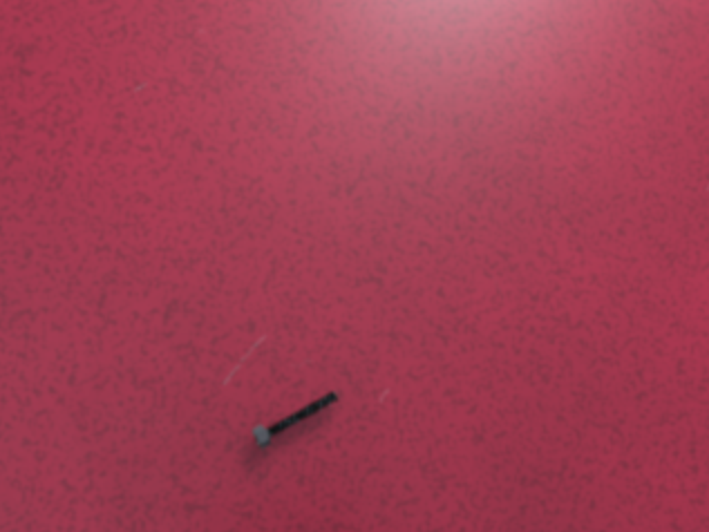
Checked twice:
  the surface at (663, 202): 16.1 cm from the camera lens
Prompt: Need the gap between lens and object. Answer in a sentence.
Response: I'll go with the given 16.1 cm.

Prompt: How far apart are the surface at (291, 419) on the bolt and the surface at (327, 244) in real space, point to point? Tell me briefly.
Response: 3.6 cm

